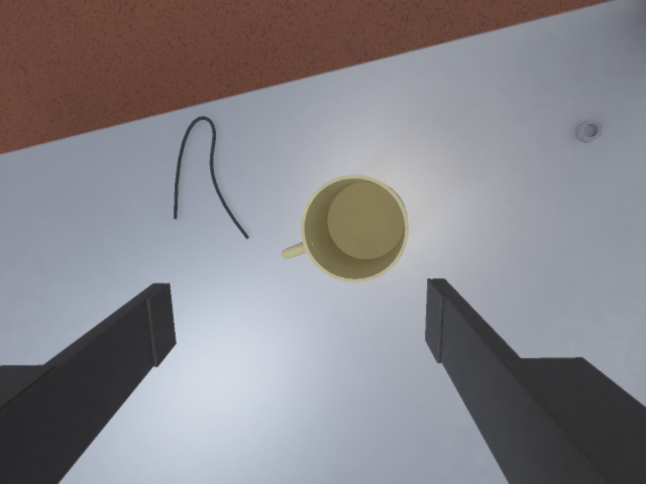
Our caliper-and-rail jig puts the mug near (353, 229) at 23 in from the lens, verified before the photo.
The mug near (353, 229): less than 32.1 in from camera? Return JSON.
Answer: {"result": true}
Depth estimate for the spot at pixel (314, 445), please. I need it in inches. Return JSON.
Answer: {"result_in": 25.3}
